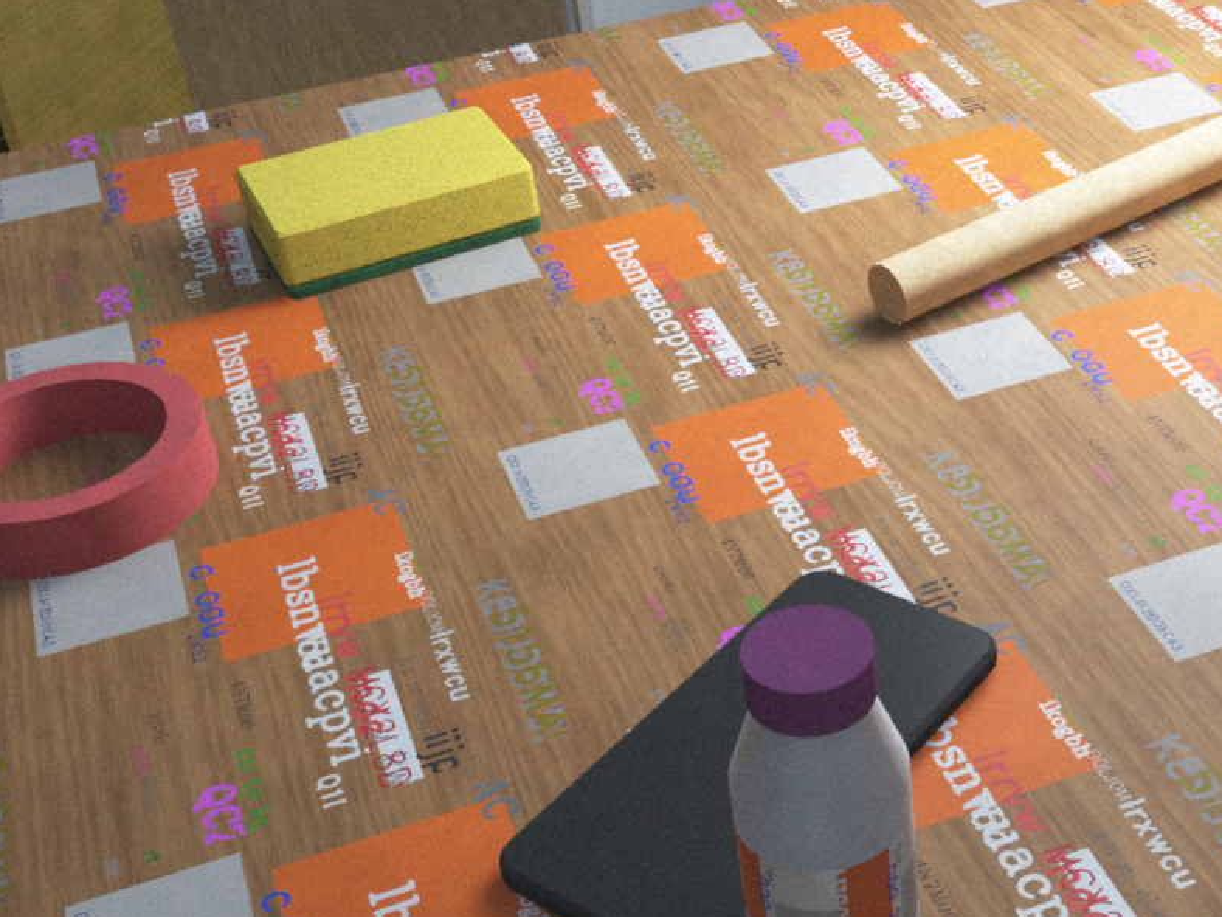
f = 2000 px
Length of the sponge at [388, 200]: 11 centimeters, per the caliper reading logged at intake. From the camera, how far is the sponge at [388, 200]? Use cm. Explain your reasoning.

Physical size ≈ 11.0 cm (given)
Edges: (255, 237), (526, 163)
Apparent size = √((526 − 255)² + (237 − 163)²) = 281 px
Distance = focal length × physical size ÷ apparent size = 2000 × 11.0 ÷ 281 = 78.3 cm
